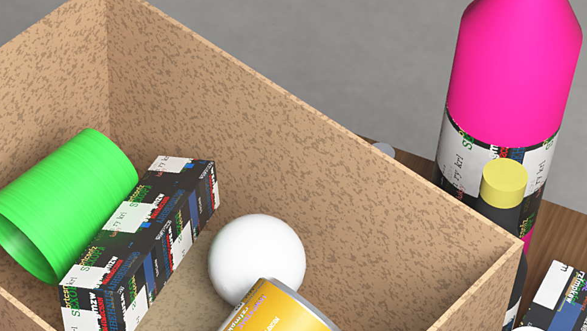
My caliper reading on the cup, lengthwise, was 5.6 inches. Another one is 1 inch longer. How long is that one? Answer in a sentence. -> That comes to 6.6 inches.
